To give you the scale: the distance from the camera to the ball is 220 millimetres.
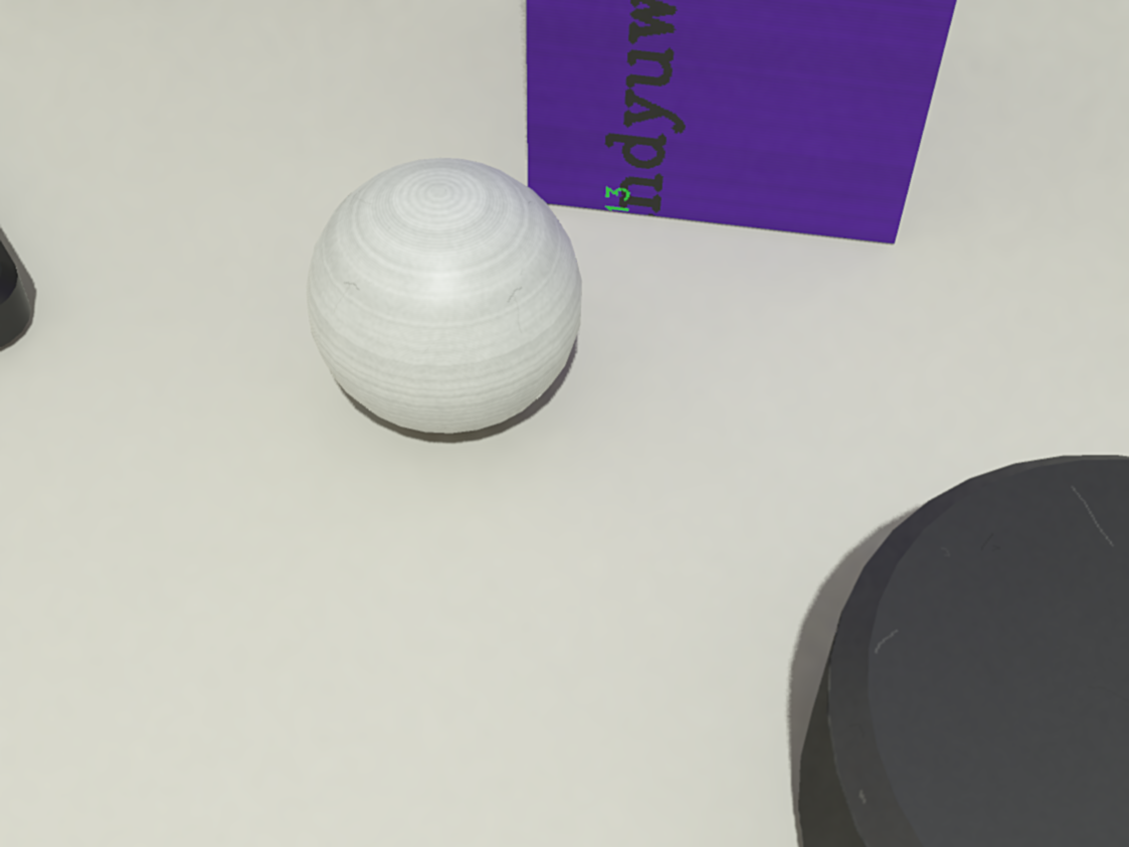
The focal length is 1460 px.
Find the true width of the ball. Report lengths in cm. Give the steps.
Depth = 22.0 cm (from the question)
Edges: (307, 295), (581, 295)
Size in pixels = 581 − 307 = 274 px
True size = depth × size in pixels ÷ focal length = 22.0 × 274 ÷ 1460 = 4.1 cm
